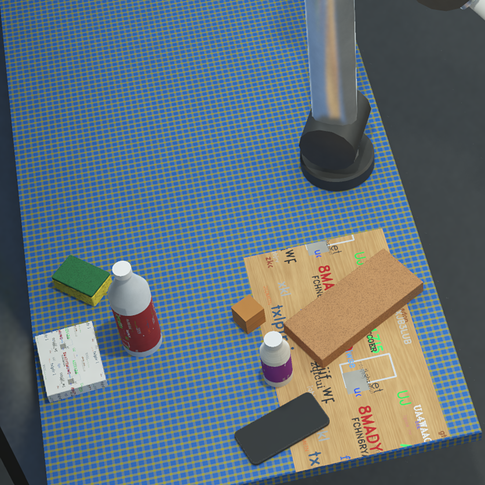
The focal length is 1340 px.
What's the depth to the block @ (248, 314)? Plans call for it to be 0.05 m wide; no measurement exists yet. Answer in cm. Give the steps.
Real size ≈ 5.1 cm
Opposite edges: (236, 322), (260, 305)
Size in pixels = √((260 - 236)² + (322 - 305)²) = 29 px
Distance from the camera = focal length · real size / size in pixels = 1340 · 5.1 / 29 = 235.7 cm
